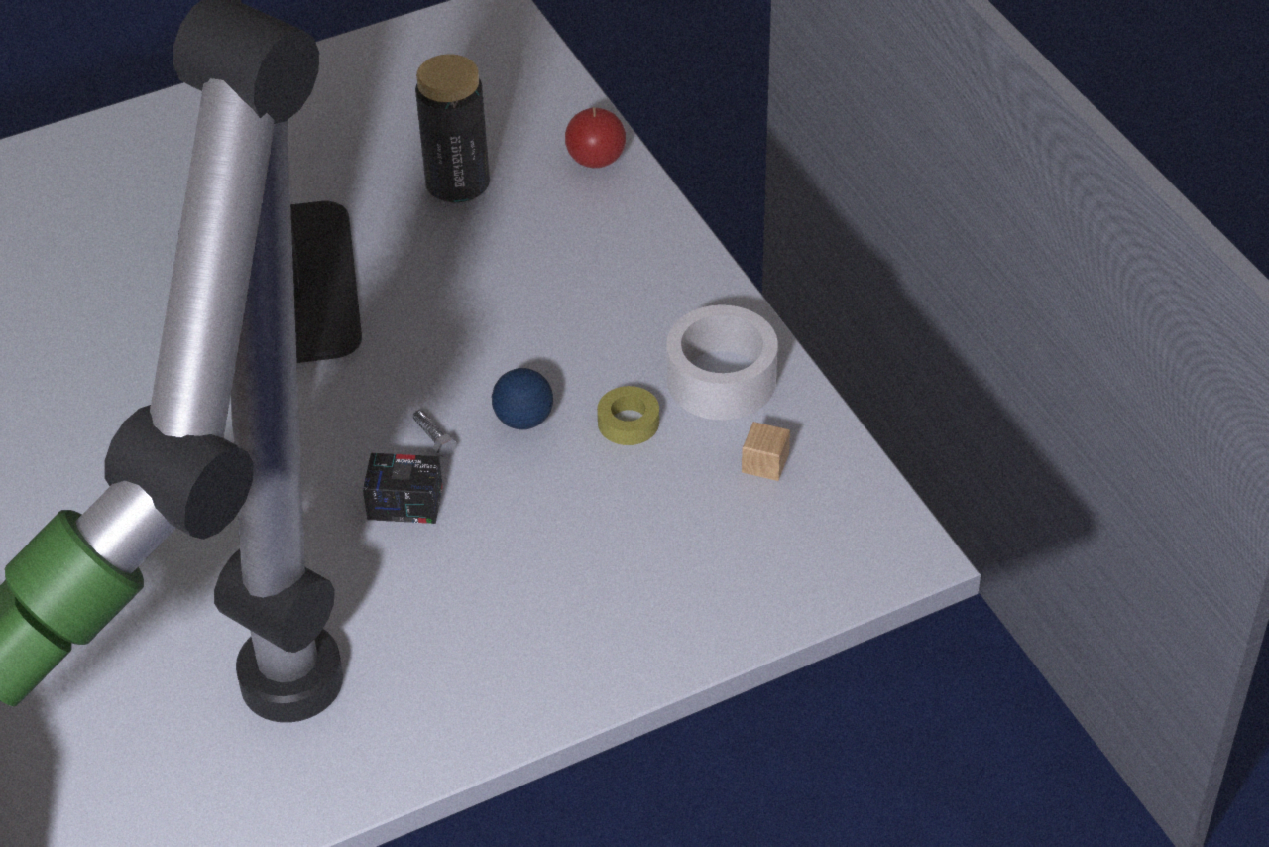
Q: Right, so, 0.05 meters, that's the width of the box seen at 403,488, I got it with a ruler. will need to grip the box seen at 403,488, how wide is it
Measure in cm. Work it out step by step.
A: True size ~ 5.0 cm (as stated)
So the width is 5.0 cm.
